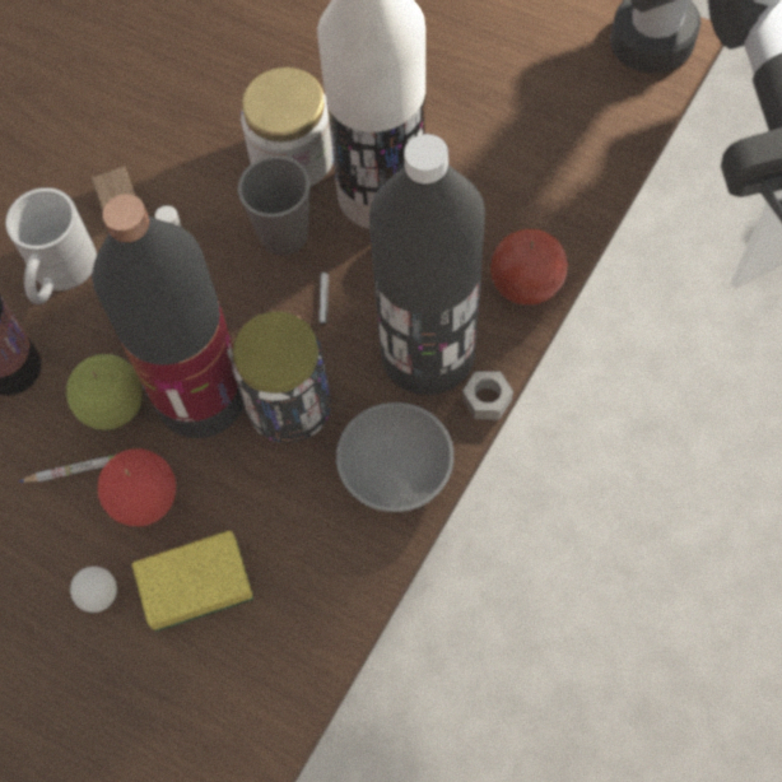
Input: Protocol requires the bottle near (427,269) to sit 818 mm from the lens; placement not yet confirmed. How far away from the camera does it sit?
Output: 911 mm
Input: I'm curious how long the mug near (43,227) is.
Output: 98 mm
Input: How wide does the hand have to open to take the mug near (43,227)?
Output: 63 mm
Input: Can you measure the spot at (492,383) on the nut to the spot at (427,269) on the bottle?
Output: 223 mm
